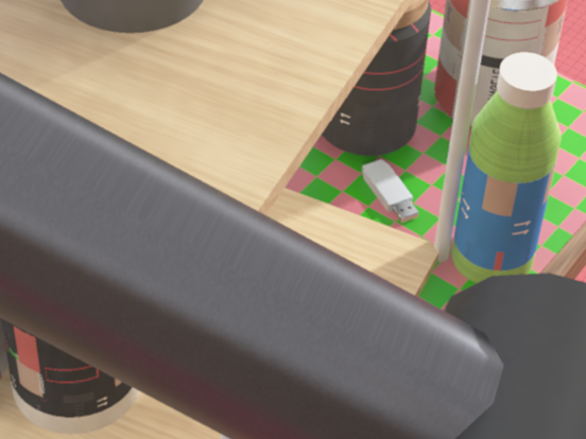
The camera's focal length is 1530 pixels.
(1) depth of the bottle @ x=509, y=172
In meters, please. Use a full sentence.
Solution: The camera depth at the bottle @ x=509, y=172 is 0.83 m.
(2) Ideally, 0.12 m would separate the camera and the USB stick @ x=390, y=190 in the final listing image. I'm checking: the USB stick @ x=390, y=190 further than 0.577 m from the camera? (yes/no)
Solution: Yes
